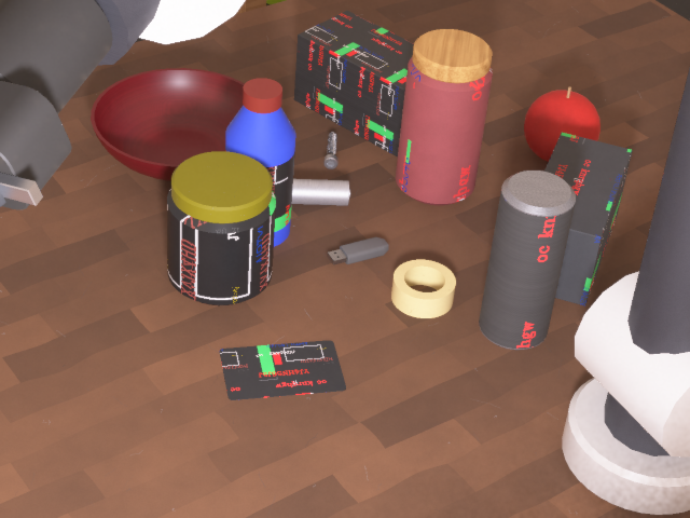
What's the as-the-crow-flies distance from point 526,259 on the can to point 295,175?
285 mm
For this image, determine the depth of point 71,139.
1274 mm
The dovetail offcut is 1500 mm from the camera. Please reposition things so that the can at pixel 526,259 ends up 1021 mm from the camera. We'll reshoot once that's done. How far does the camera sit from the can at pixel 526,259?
1042 mm
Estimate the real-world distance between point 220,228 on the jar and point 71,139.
269 mm
